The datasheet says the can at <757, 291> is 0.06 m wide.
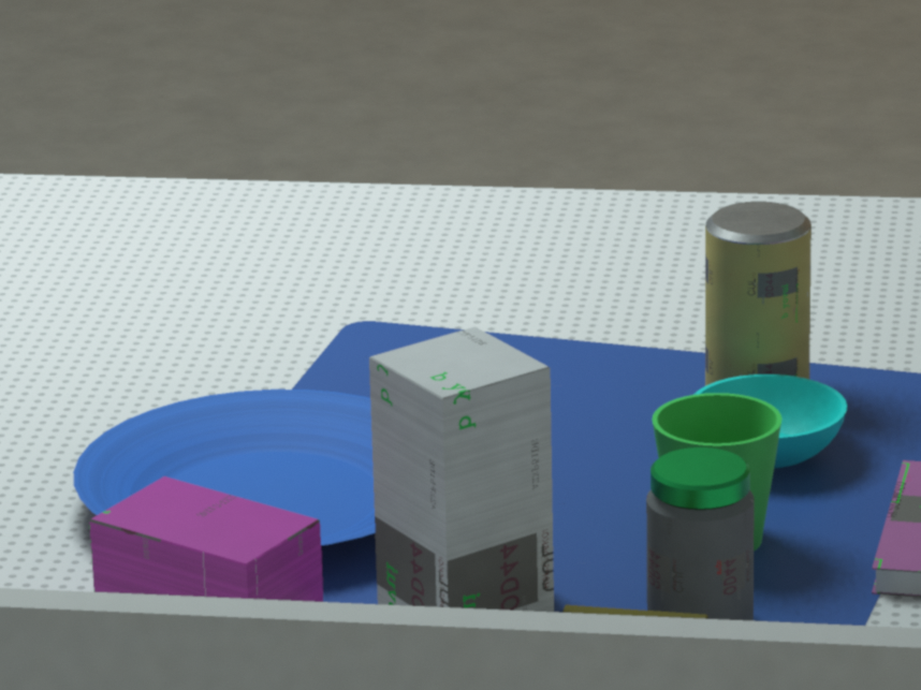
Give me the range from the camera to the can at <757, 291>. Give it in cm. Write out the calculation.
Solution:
True size = 6.0 cm (given)
Edges: (705, 294), (809, 294)
Size in pixels = 809 - 705 = 104 px
Focal length ≈ 4340 px
Depth = focal length × true size / size in pixels = 4340 × 6.0 / 104 = 250.4 cm
